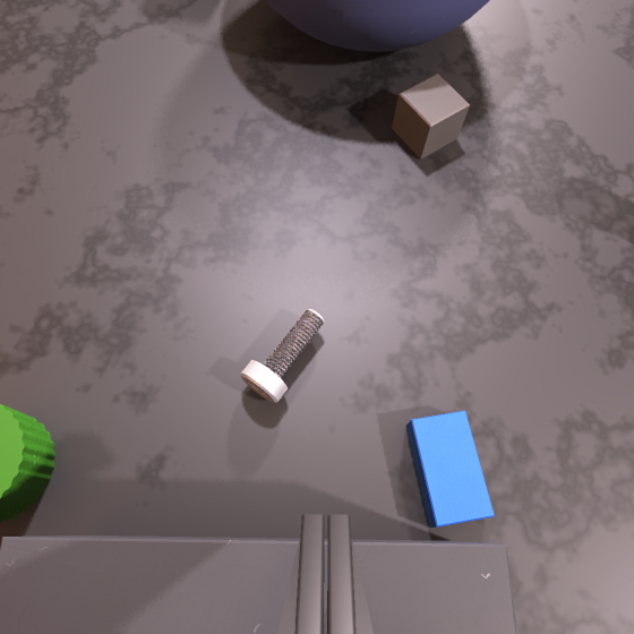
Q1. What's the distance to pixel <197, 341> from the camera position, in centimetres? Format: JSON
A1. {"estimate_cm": 27.4}

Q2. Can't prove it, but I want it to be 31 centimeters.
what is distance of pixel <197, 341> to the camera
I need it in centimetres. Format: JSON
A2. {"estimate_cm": 27.4}

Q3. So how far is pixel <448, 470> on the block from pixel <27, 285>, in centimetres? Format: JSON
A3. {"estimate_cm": 24}

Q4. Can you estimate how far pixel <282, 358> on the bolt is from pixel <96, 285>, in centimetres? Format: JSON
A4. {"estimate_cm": 11.5}

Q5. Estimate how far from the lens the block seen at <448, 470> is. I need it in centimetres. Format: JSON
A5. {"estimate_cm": 23.5}

